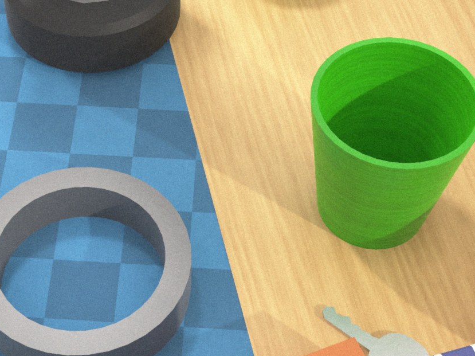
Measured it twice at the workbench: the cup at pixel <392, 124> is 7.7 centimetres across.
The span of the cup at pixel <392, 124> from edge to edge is 7.7 centimetres.
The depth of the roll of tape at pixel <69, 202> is 57.7 centimetres.
